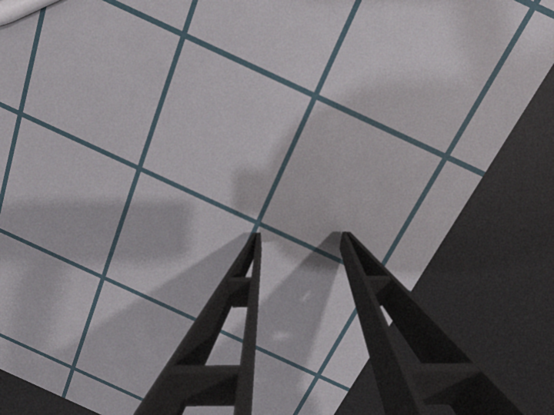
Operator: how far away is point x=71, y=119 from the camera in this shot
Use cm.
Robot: 10.8 centimetres.
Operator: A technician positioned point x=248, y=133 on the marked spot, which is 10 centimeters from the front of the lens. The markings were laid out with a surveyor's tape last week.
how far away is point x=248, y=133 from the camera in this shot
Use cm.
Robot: 10 centimetres.
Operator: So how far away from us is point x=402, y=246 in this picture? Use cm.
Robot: 10.3 centimetres.
